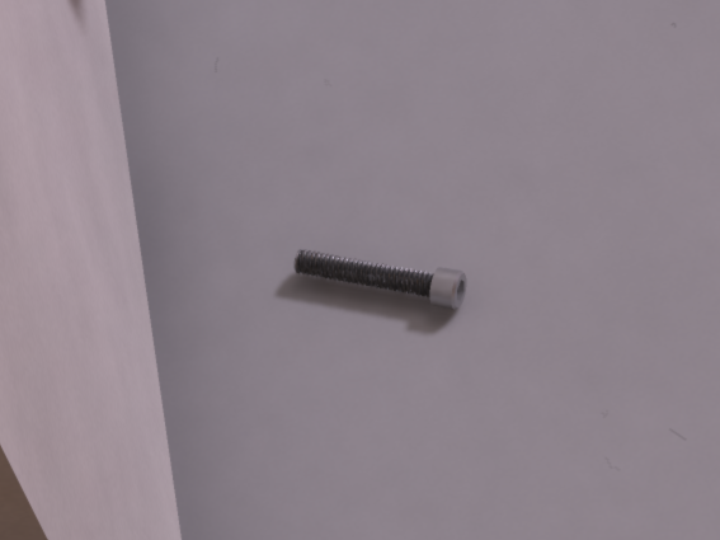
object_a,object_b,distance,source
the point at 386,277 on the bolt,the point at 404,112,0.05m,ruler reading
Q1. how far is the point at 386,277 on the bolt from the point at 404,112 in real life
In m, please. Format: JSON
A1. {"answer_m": 0.05}

